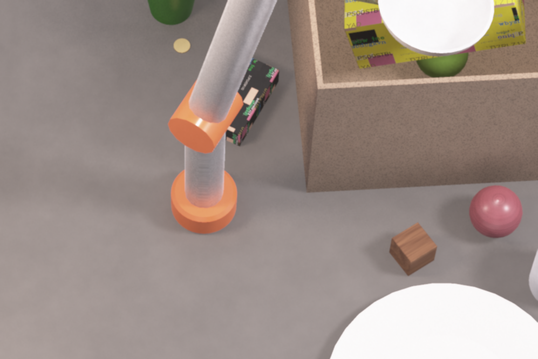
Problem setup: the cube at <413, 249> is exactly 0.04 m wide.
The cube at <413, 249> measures 0.04 m across.
